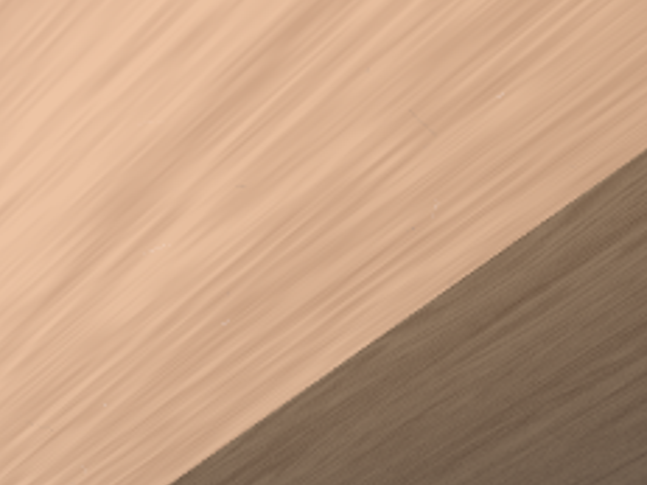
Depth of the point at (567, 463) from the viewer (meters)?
2.652 m.

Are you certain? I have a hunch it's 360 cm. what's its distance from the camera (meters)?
2.652 m.

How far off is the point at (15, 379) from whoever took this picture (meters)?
0.329 m.

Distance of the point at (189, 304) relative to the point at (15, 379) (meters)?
0.065 m.

